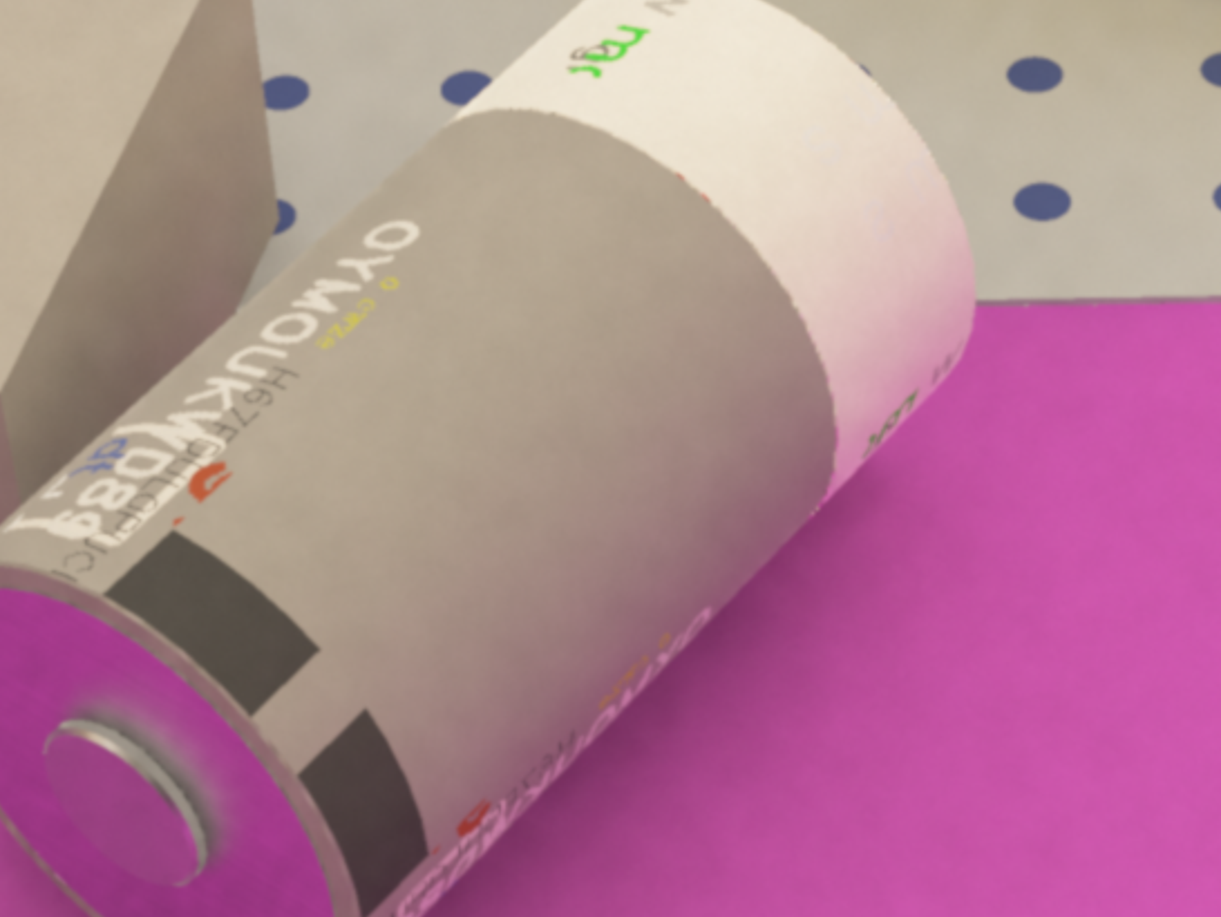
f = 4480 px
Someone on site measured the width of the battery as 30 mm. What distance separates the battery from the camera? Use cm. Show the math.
Real size: about 3.0 cm (as stated)
Edges: (268, 286), (656, 674)
Apparent size = sqrt((656 - 268)^2 + (674 - 286)^2) = 549 px
Depth = focal length * real size / apparent size = 4480 * 3.0 / 549 = 24.5 cm
